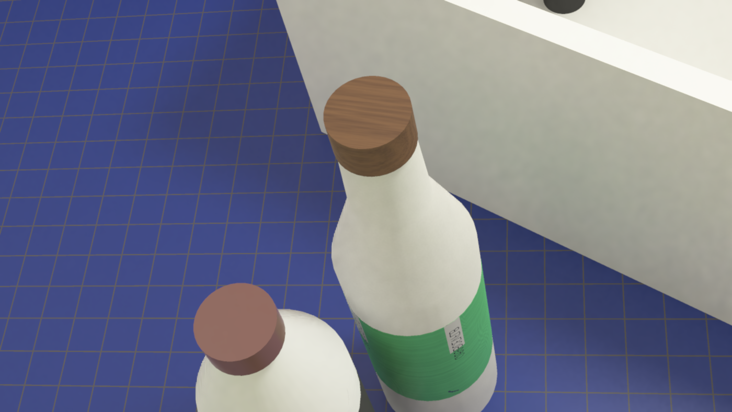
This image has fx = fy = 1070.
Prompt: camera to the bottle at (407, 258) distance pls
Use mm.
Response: around 403 millimeters

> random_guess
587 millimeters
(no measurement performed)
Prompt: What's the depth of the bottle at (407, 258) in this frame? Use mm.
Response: around 403 millimeters

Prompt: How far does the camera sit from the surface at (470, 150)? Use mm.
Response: around 552 millimeters

